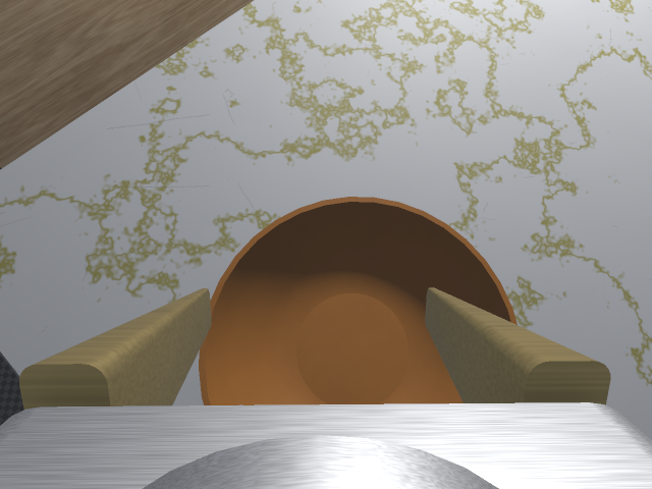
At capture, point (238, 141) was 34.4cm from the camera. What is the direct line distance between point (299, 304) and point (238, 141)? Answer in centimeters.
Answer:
15cm
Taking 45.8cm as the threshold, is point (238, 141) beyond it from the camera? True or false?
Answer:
False
